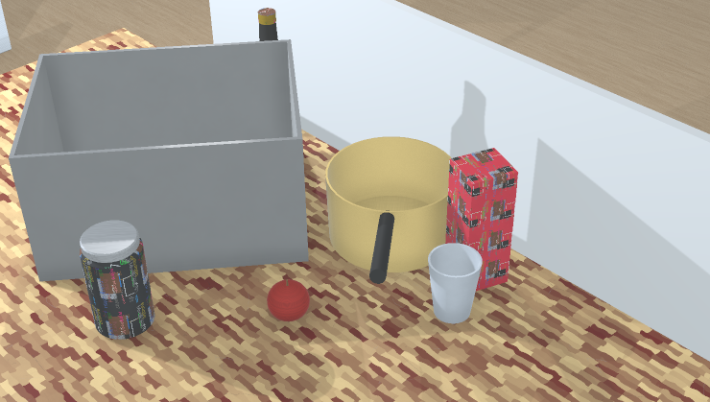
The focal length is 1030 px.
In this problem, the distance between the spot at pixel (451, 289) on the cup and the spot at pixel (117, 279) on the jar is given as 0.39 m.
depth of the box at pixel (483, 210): 1.23 m
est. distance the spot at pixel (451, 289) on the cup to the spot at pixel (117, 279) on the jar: 0.39 m
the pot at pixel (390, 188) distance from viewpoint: 1.47 m
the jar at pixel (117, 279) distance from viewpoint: 1.19 m
